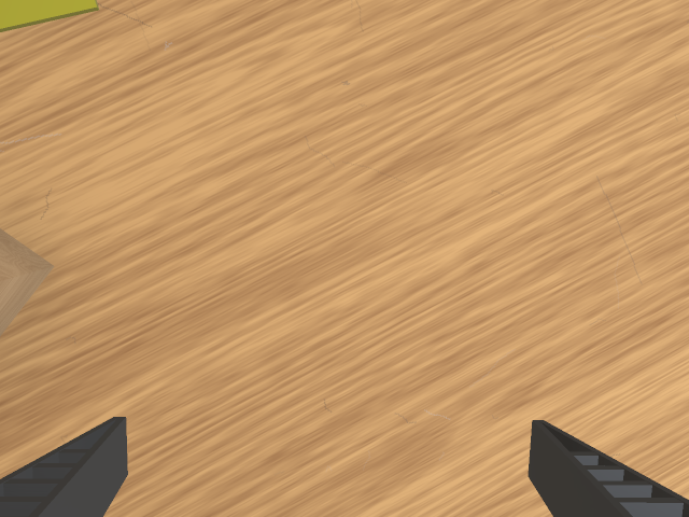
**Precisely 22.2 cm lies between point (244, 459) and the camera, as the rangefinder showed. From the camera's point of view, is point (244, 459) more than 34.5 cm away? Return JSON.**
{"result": false}

